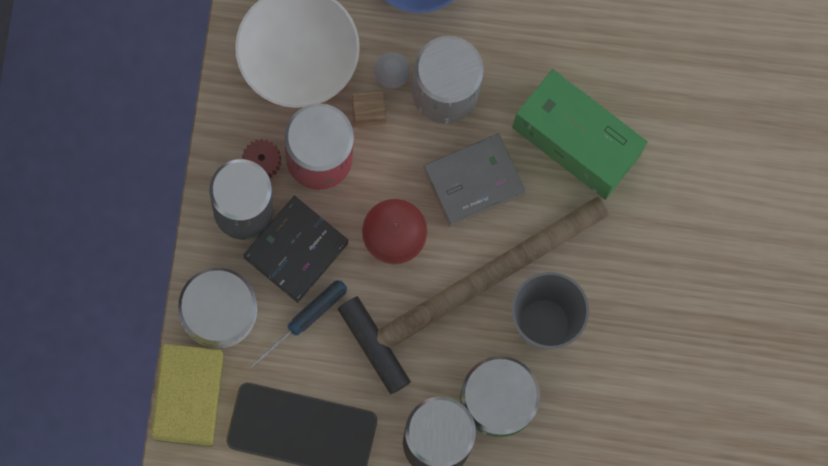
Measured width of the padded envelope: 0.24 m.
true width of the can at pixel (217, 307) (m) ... 0.08
